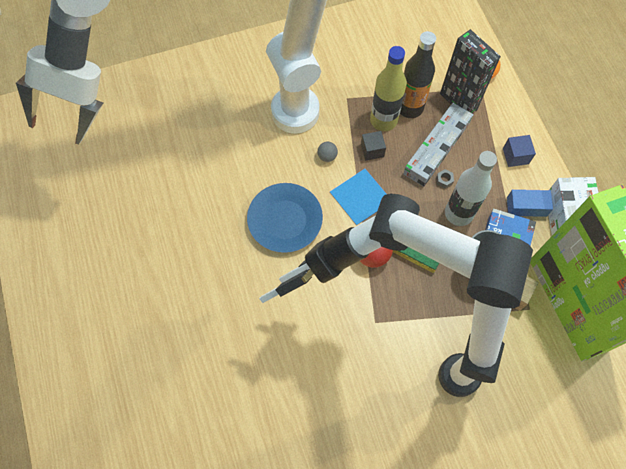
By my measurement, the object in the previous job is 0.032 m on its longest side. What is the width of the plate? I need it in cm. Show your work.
Distance from the camera ≈ 130.6 cm
Edges: (247, 217), (322, 217)
Apparent size = 322 - 247 = 75 px
Focal length ≈ 650 px
True size = distance from the camera * apparent size / focal length = 130.6 * 75 / 650 = 15.1 cm
